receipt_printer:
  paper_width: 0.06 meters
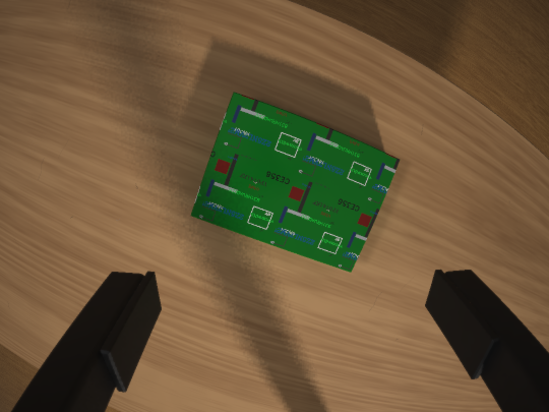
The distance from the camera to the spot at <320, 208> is 0.253 meters.
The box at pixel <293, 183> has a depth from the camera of 0.249 meters.
